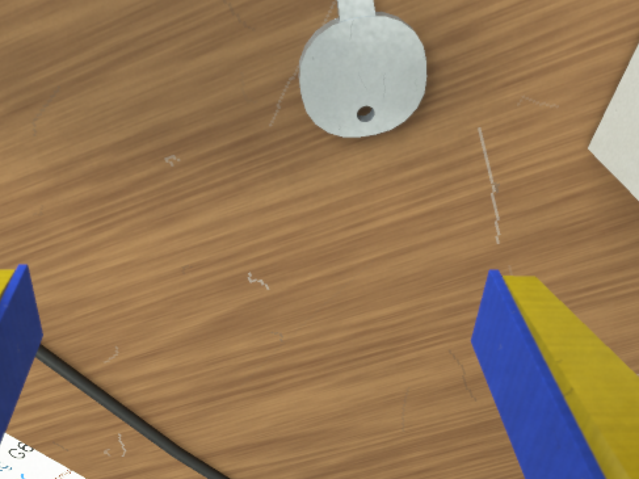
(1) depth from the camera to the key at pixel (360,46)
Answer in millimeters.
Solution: 140
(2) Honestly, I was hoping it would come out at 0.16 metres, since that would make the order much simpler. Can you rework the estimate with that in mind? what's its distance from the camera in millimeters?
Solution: 140
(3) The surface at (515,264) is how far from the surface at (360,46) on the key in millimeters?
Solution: 77
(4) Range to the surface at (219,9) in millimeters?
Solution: 135
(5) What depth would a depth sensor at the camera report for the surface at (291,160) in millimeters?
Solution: 158
